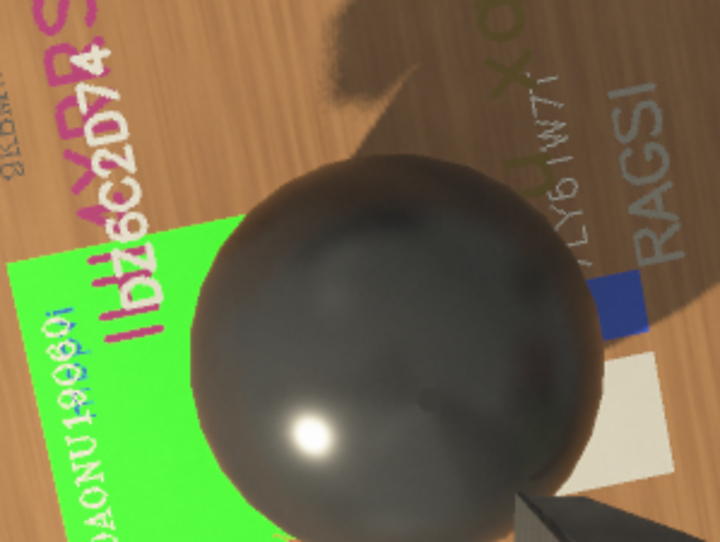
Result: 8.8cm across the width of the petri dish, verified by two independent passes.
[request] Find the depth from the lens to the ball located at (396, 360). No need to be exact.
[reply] 15cm
